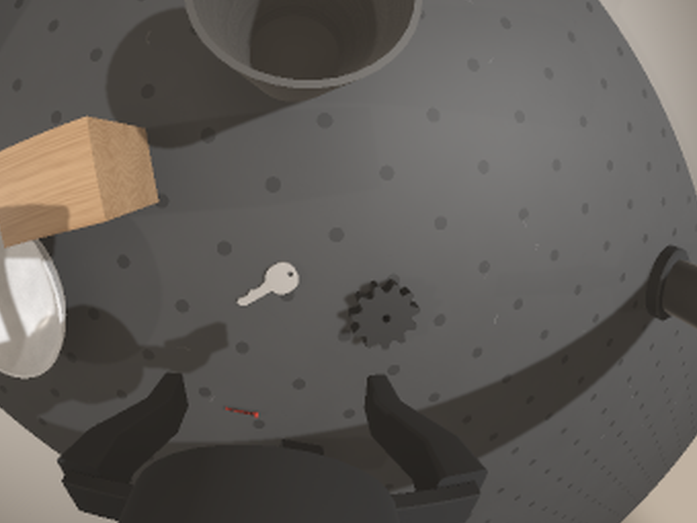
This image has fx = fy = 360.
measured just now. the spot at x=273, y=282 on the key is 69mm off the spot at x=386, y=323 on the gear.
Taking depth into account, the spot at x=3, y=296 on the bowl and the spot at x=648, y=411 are 687mm apart.
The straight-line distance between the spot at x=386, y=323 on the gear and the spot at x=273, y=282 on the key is 69mm.
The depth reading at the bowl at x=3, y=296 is 162mm.
